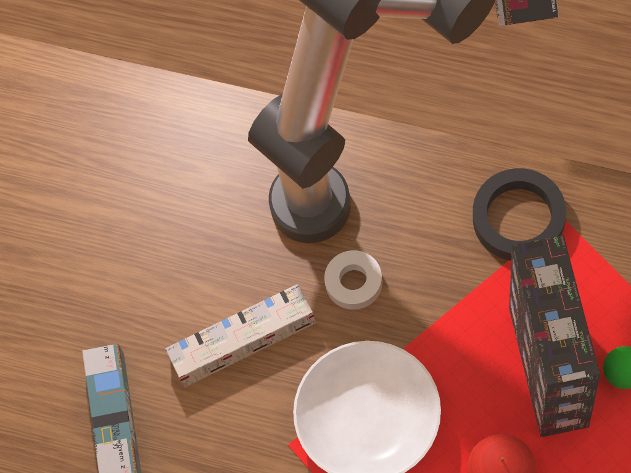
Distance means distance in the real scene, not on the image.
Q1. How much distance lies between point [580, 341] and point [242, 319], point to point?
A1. Approx. 0.42 m

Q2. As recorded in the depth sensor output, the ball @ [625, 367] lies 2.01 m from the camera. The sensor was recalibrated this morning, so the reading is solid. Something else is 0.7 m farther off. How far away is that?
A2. 2.71 m

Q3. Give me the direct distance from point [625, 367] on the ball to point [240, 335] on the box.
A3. Approx. 0.44 m

